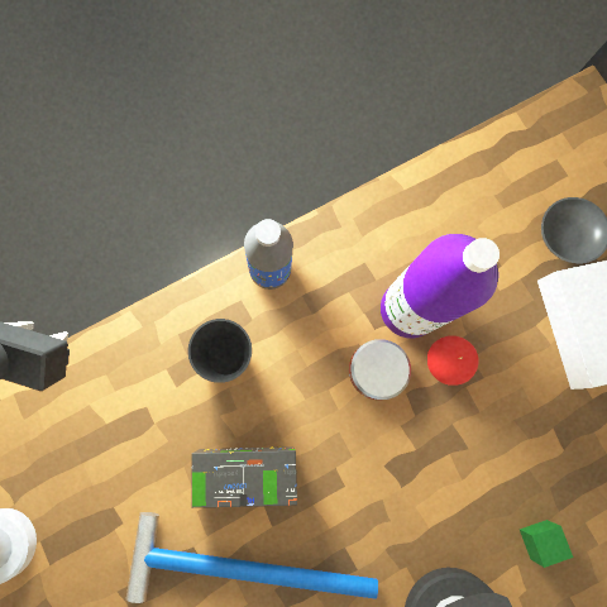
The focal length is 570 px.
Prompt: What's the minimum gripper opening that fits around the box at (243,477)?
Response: 7.2 centimetres

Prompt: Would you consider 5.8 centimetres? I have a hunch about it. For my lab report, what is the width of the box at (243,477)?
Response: 7.2 centimetres

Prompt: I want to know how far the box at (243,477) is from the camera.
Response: 73.2 centimetres

